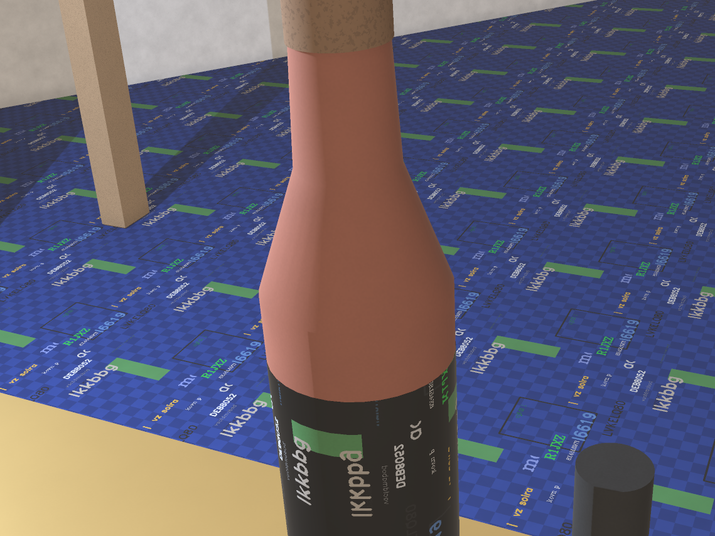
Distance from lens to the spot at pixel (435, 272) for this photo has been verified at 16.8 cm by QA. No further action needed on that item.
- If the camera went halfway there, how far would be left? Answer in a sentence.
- That would be 8.4 cm.
